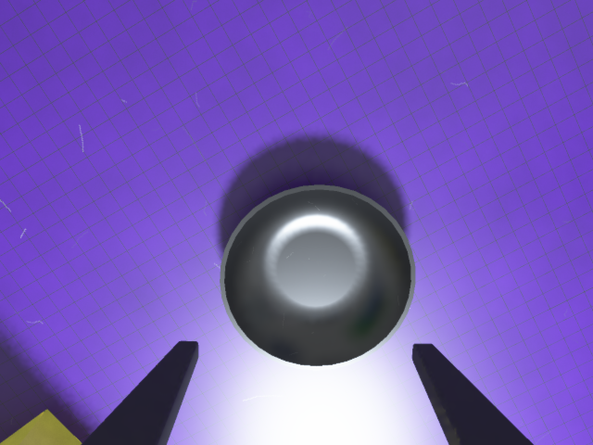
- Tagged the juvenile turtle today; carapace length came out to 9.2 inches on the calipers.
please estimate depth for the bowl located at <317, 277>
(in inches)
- 13.9 inches
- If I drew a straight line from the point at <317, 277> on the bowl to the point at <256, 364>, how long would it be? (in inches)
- 3.3 inches
